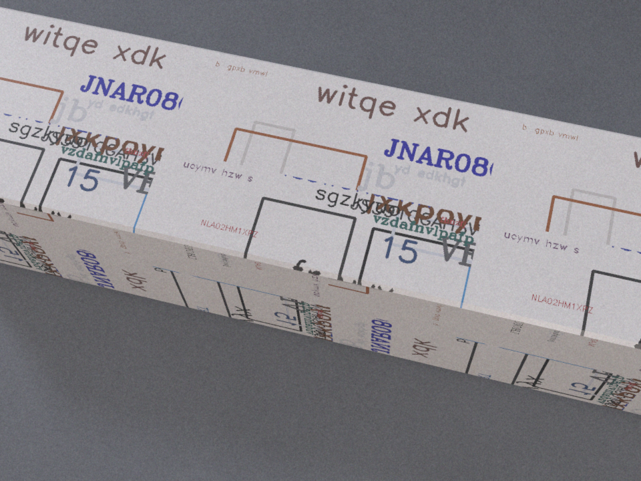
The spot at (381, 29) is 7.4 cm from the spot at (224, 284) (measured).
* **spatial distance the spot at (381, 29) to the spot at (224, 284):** 7.4 cm
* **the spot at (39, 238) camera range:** 17.8 cm
